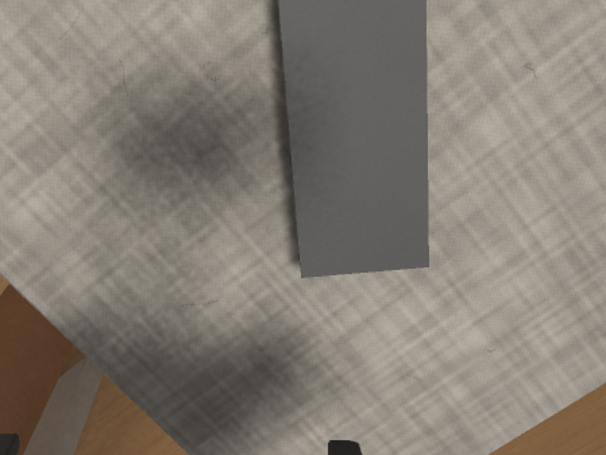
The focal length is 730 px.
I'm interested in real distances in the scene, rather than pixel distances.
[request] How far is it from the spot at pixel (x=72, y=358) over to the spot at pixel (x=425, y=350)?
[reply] About 118.7 centimeters apart.
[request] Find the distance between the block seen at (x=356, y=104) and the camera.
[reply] 23.6 centimeters.
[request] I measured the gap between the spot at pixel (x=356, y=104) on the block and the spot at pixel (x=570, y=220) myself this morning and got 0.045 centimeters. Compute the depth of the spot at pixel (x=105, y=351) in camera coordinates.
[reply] It's 29.9 centimeters away.
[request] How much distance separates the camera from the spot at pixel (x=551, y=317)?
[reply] The camera is 30.3 centimeters from the spot at pixel (x=551, y=317).
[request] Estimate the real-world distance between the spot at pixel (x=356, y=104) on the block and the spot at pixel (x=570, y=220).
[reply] 0.045 centimeters can't be right. It looks like about 10.6 centimeters.
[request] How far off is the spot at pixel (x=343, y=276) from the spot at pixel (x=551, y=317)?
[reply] Somewhere around 8.7 centimeters.
